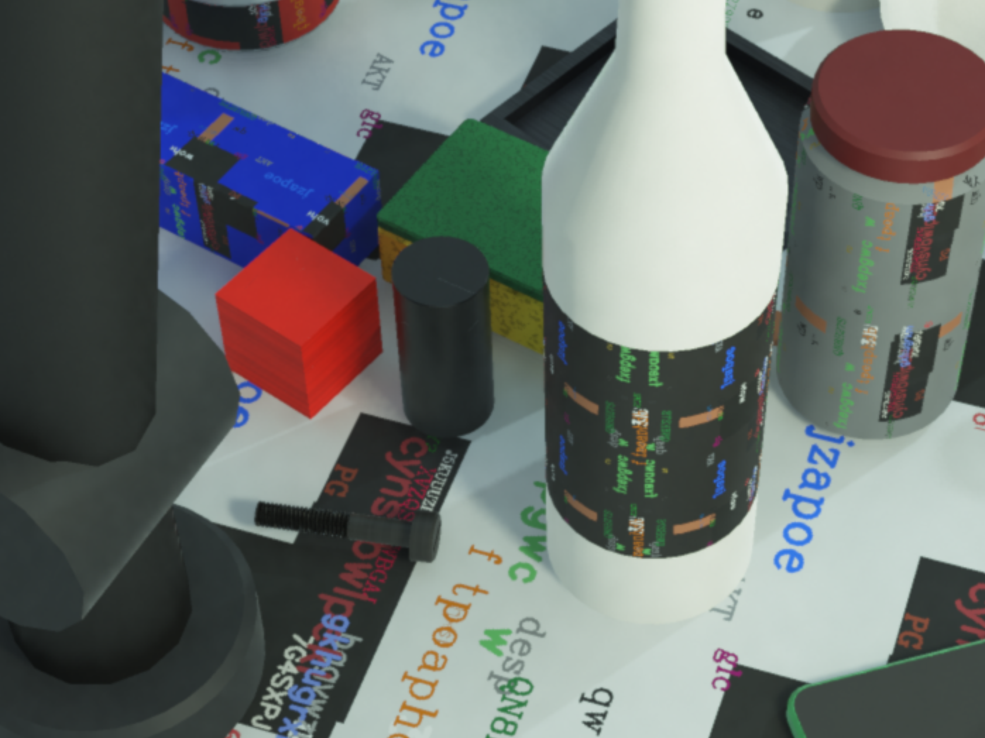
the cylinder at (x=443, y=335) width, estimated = 3.4 centimetres
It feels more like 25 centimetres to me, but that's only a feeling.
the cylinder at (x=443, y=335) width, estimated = 3.4 centimetres
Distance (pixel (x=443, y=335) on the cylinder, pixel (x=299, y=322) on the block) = 6.1 centimetres
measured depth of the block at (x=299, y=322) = 88.9 centimetres
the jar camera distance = 81.4 centimetres
